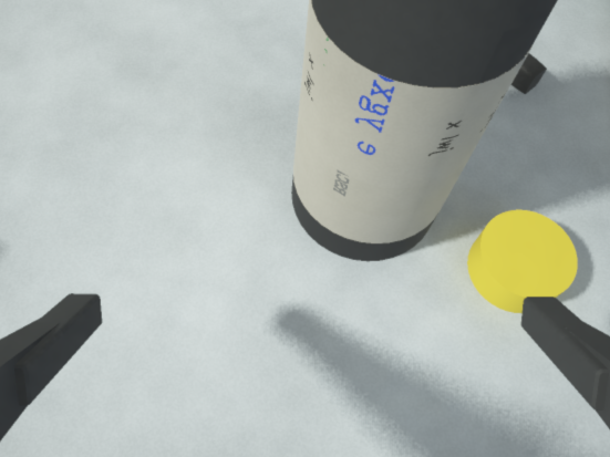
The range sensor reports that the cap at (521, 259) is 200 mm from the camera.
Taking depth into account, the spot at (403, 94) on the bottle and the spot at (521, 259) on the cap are 94 mm apart.
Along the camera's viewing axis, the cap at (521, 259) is 200 mm out.
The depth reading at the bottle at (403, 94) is 132 mm.
